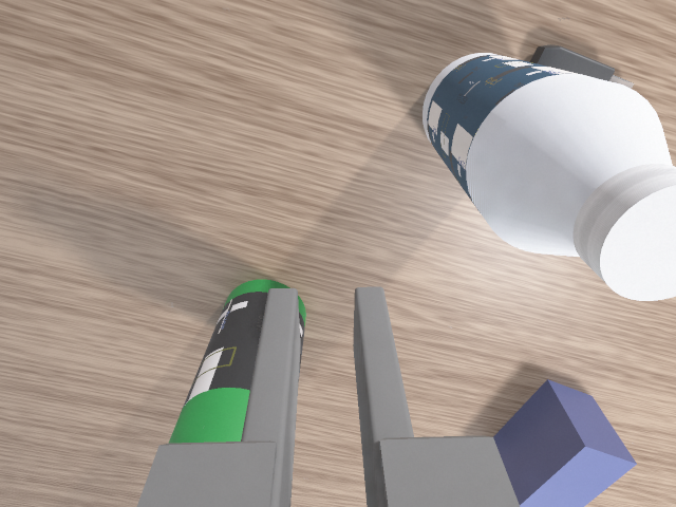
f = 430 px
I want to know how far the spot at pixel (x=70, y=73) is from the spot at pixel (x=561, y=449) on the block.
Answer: 384 mm
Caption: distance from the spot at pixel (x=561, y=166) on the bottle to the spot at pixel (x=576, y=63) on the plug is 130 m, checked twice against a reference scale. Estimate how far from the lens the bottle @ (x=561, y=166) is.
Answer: 114 mm
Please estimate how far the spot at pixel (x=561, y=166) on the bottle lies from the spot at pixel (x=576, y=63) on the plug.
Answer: That 130 m doesn't fit this picture. I'd estimate 132 mm.
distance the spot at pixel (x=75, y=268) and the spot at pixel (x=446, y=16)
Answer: 274 mm
